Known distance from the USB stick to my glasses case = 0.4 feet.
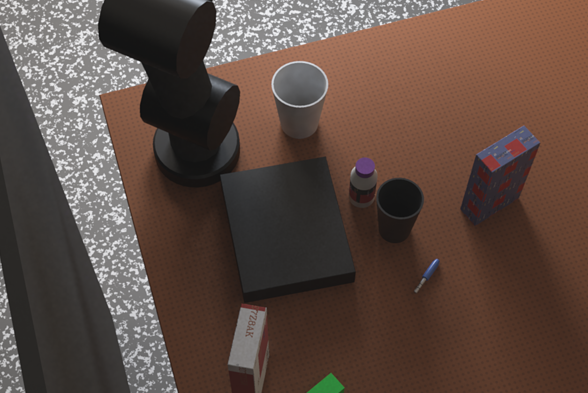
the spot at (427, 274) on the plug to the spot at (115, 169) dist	4.5 feet
